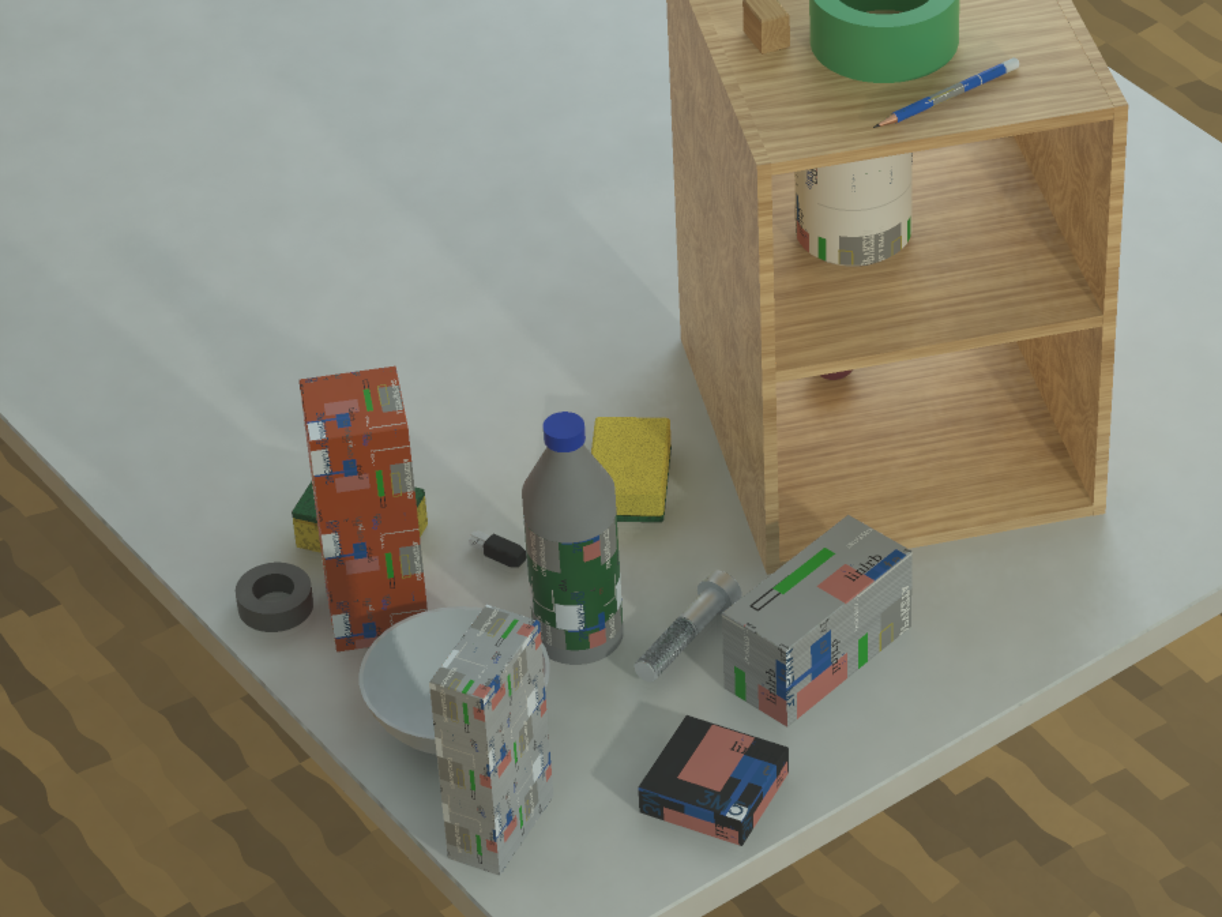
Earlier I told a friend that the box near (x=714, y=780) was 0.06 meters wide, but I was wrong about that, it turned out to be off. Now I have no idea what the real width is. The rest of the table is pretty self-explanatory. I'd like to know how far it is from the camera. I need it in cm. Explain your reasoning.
Actual span: about 8.8 cm
Opposite edges: (656, 760), (772, 799)
Span in pixels = sqrt((772 - 656)^2 + (799 - 760)^2) = 122 px
Focal length: about 3800 px
Depth = focal length * actual span / span in pixels = 3800 * 8.8 / 122 = 274.1 cm
